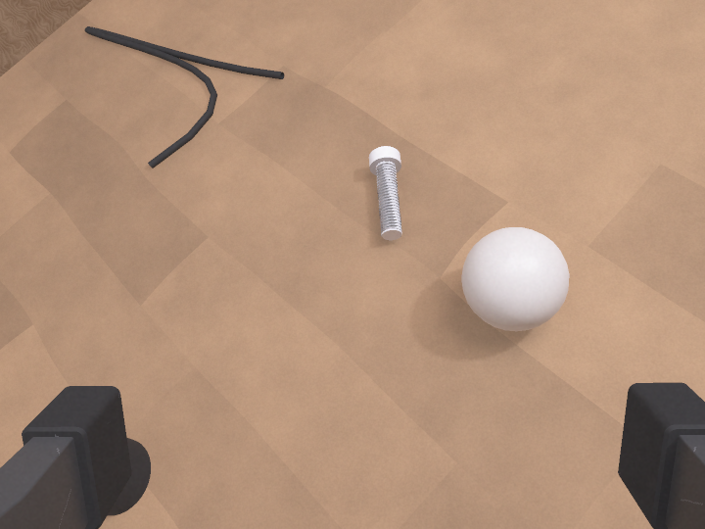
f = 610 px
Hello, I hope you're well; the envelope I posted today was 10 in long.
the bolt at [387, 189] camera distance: 11 in.
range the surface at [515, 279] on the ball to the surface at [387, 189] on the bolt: 3 in.
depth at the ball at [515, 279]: 9 in.
